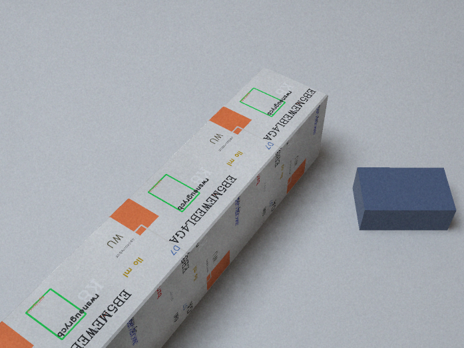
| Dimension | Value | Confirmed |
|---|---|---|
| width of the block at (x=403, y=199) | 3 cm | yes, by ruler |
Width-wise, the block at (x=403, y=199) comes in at 3 cm.
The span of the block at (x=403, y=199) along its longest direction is 4 cm.
